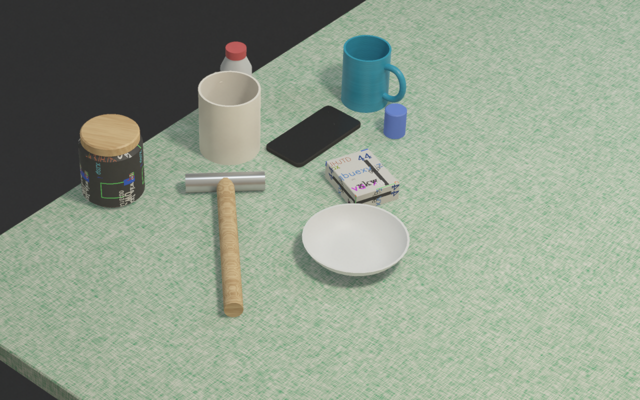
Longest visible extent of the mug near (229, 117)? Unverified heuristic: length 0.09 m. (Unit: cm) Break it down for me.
Depth ~ 231.0 cm
Edge pixels: (229, 71), (229, 164)
Apparent size = 164 - 71 = 93 px
Focal length ~ 1630 px
Actual size = depth * apparent size / focal length = 231.0 * 93 / 1630 = 13.2 cm
